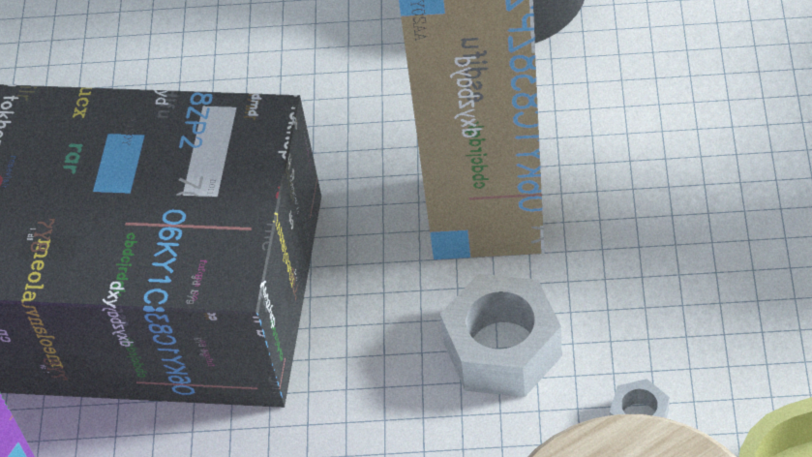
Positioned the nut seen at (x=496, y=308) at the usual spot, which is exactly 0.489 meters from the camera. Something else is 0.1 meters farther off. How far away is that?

0.589 meters

